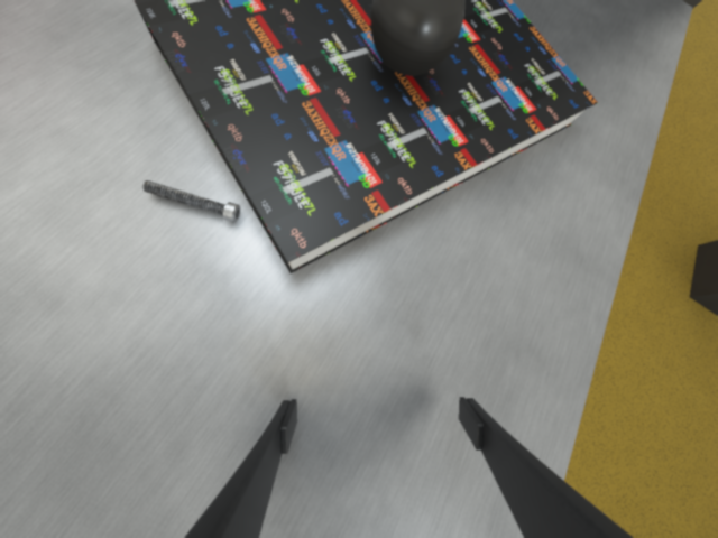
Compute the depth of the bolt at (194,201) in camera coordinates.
0.133 m.
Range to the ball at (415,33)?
0.128 m.
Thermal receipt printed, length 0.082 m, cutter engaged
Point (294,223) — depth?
0.125 m.
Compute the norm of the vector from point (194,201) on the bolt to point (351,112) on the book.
0.091 m.
